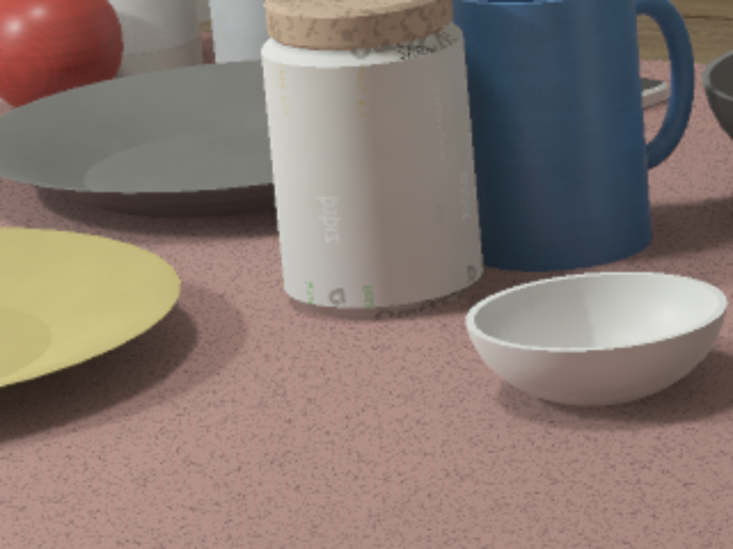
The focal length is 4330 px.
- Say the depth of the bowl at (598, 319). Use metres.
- 1.56m
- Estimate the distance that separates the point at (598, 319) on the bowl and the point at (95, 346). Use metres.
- 0.18m
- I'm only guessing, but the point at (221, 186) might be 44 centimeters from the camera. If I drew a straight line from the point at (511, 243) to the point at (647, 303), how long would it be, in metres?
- 0.13m
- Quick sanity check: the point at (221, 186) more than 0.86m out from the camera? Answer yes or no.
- yes
